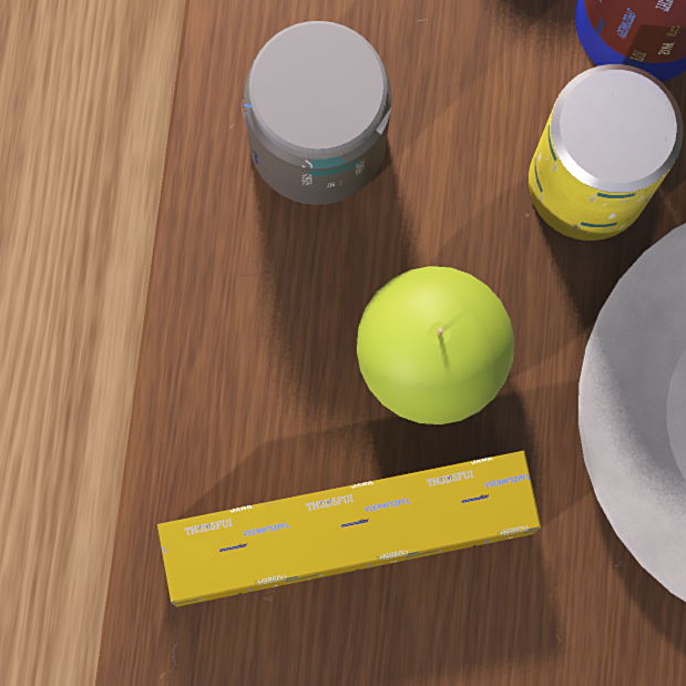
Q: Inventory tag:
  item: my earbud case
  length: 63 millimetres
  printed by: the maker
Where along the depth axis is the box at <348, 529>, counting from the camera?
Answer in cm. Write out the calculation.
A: True span ≈ 18.9 cm
Edge pixels: (166, 565), (532, 491)
Span in pixels = sqrt((532 - 166)^2 + (565 - 491)^2) = 373 px
Focal length ≈ 2150 px
Depth = focal length * true span / span in pixels = 2150 * 18.9 / 373 = 108.9 cm
